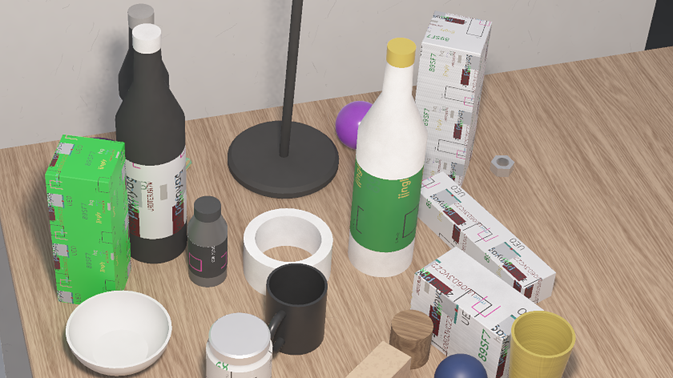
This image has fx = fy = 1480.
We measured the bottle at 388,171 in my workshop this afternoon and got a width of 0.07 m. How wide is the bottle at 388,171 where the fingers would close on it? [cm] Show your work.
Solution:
Actual span = 7.0 cm (as stated)
No estimate is needed, so the answer is 7.0 cm.
